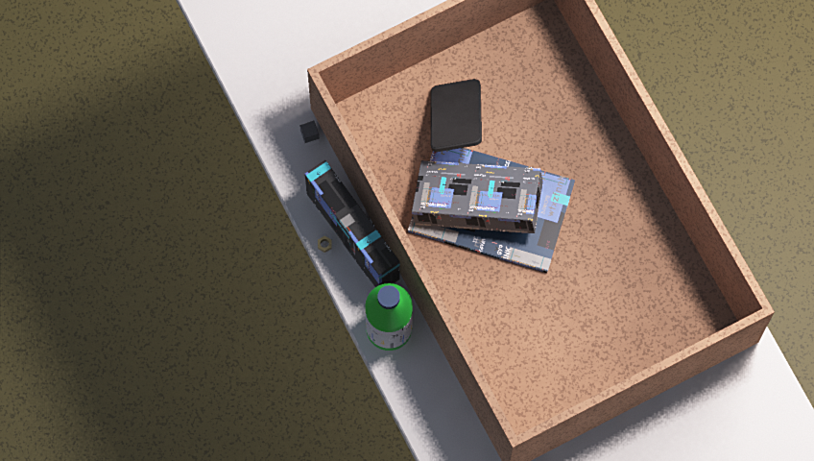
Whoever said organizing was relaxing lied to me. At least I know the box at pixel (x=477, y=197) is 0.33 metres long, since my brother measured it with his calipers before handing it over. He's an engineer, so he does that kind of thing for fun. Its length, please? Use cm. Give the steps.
True size ≈ 33.0 cm, as given
No estimate is needed, so the answer is 33.0 cm.
